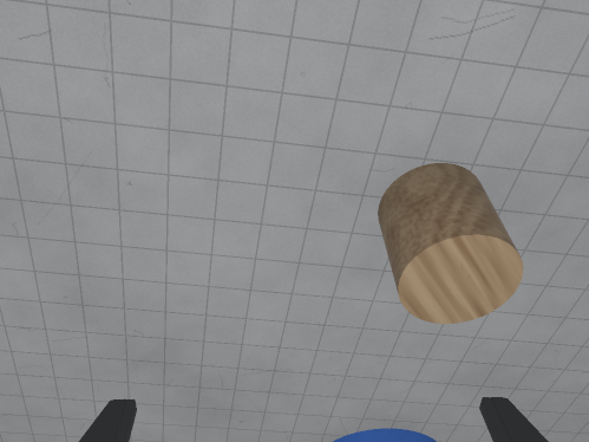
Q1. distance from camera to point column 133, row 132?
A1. 211 mm

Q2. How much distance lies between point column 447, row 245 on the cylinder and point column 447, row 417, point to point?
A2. 188 mm

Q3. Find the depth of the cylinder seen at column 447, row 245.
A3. 192 mm

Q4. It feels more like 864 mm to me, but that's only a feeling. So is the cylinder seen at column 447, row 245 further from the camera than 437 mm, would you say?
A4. Nope

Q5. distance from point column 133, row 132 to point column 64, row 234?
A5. 62 mm

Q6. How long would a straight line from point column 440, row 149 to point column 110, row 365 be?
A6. 203 mm

